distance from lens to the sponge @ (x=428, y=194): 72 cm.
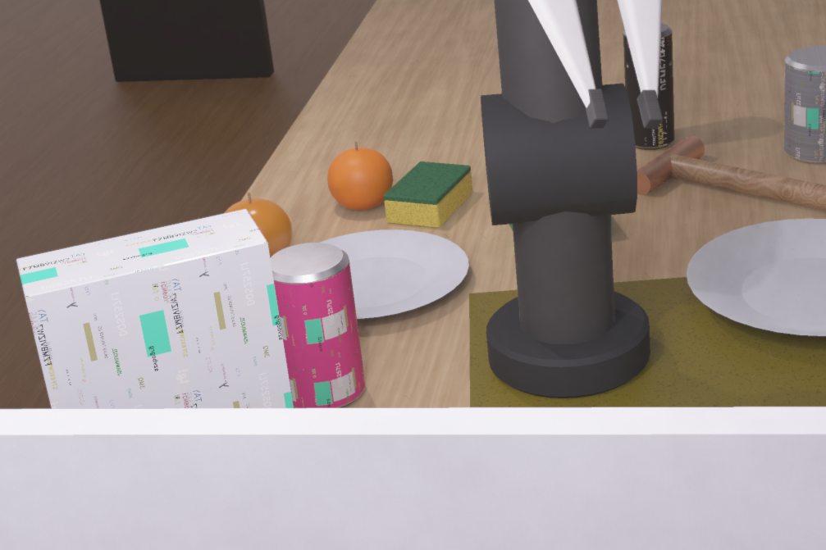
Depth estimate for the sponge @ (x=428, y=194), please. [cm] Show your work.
Distance ≈ 72.0 cm (from the question)
No estimate is needed, so the answer is 72.0 cm.
